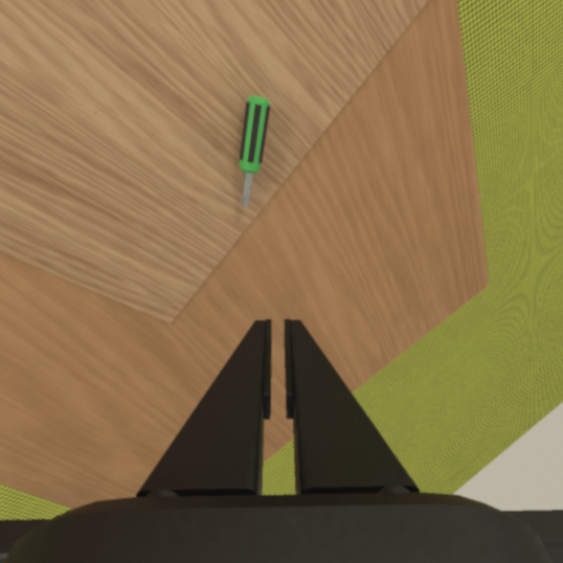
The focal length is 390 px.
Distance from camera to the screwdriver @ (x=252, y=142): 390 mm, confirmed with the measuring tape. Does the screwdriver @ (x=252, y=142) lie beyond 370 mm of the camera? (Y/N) Y.
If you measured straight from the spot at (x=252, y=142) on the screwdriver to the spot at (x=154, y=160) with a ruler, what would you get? ~98 mm.
